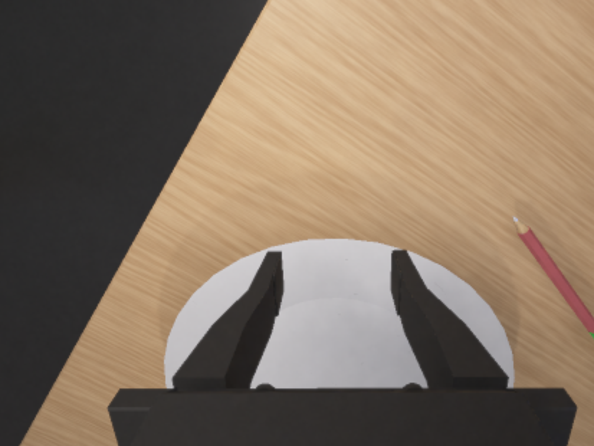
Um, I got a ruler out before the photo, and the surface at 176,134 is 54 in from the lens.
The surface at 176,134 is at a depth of 54 in.
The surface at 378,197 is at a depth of 9.5 in.
